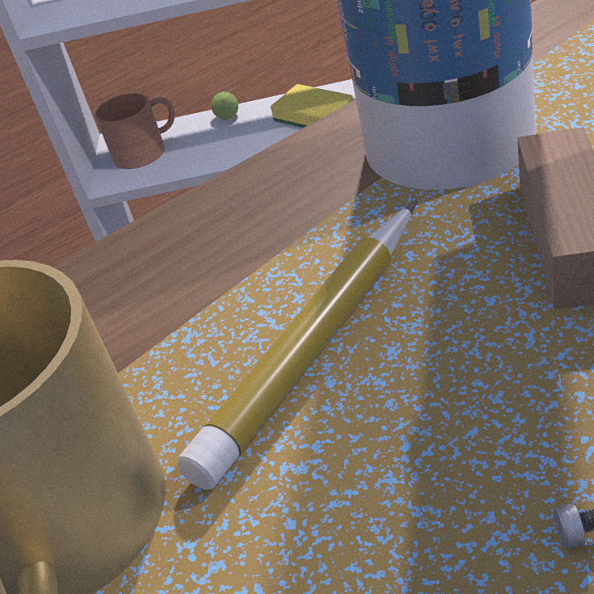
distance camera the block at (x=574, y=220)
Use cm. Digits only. 31.5
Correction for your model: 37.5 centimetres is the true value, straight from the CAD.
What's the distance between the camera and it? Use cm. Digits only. 37.5
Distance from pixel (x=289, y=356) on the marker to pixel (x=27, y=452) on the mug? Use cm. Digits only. 12.1
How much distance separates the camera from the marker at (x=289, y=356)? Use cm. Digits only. 36.7
